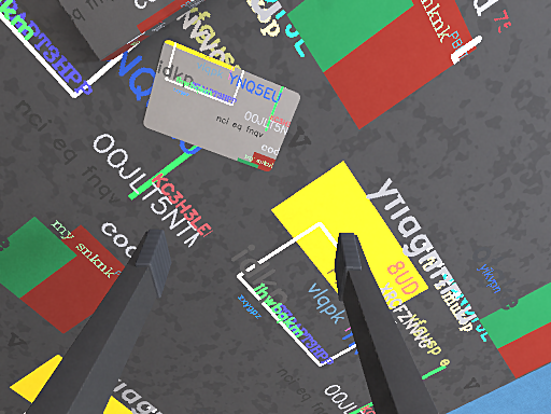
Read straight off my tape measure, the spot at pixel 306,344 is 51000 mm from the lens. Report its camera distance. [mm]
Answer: Roughly 312 mm. The 51000 mm figure must have the wrong number or unit.
